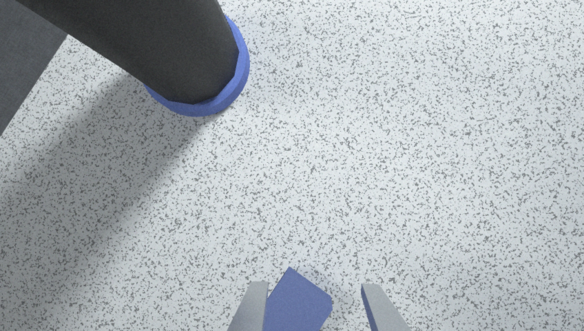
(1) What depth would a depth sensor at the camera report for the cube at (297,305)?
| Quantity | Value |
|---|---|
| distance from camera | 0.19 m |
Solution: 0.19 m
